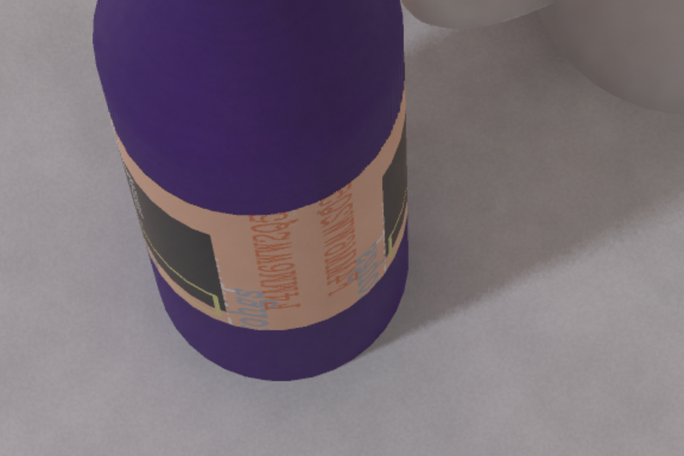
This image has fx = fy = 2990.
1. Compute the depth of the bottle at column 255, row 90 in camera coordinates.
54.8 centimetres from the camera.
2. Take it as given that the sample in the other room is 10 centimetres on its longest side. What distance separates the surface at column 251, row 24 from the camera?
53.5 centimetres, roughly.
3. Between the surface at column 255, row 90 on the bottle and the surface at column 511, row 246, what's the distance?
17 centimetres
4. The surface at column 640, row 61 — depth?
69.2 centimetres, roughly.
